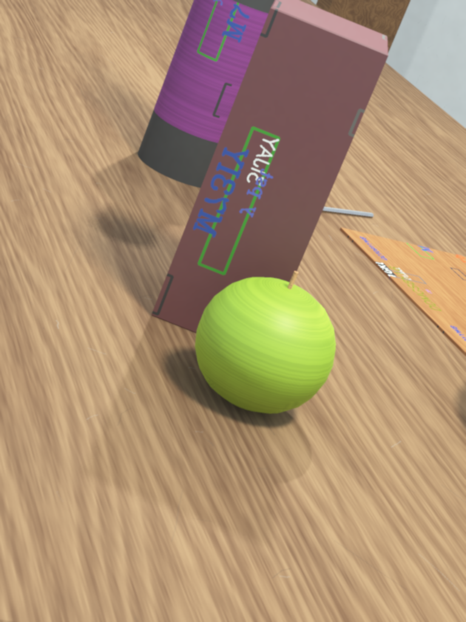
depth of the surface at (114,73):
138.3 centimeters
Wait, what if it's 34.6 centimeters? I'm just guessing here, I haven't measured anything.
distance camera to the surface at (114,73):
138.3 centimeters
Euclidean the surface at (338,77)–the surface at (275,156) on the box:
5.8 centimeters
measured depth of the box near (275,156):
81.6 centimeters
